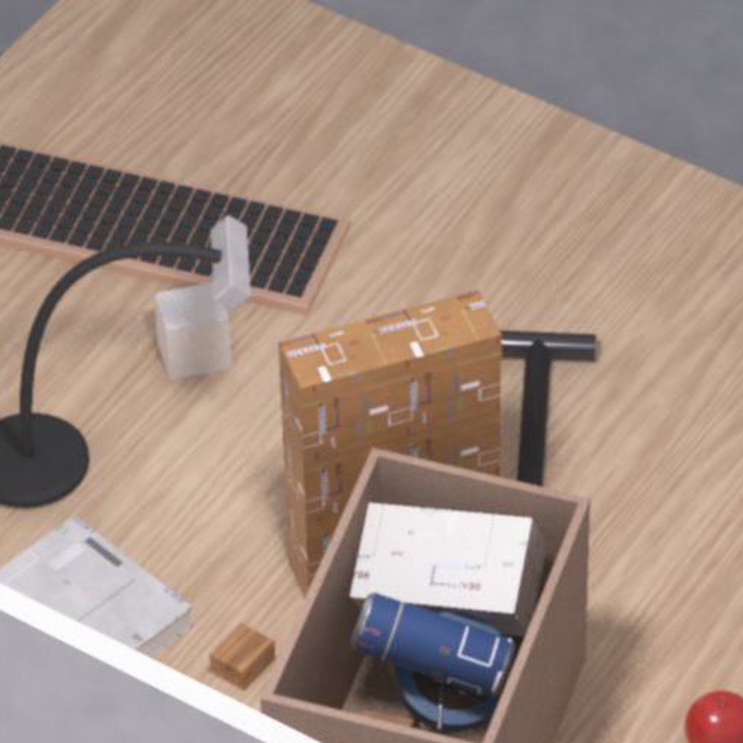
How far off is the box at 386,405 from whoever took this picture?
12.6 feet
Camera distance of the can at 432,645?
12.2 feet
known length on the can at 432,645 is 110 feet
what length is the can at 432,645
That 110 feet doesn't fit this picture. I'd estimate 0.4 feet.
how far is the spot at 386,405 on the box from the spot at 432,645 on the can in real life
0.8 feet
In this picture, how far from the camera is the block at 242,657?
12.9 feet
